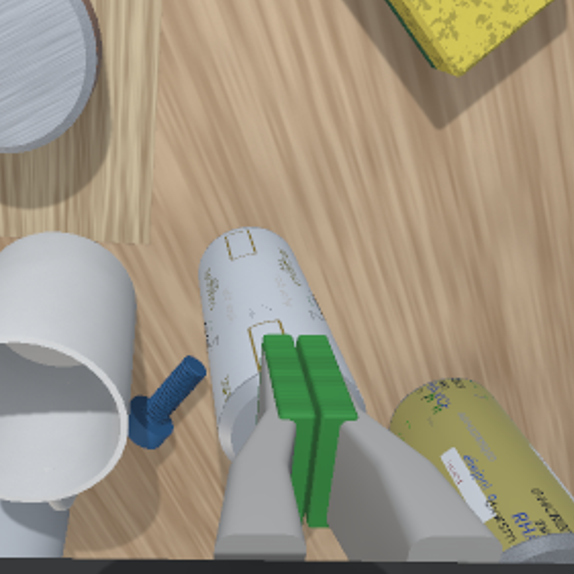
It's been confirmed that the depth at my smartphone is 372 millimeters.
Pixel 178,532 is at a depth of 419 millimeters.
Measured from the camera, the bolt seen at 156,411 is 343 millimeters away.
